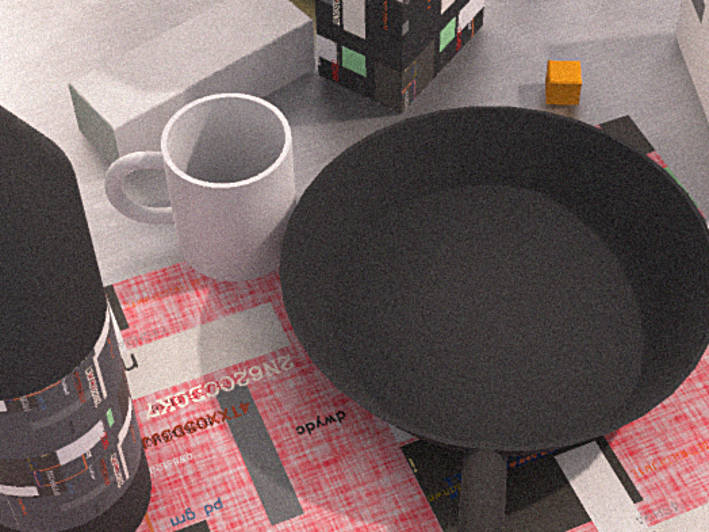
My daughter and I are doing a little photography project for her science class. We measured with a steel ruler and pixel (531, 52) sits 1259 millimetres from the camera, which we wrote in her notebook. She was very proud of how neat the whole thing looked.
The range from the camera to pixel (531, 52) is 1259 millimetres.
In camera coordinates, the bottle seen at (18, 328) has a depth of 749 millimetres.
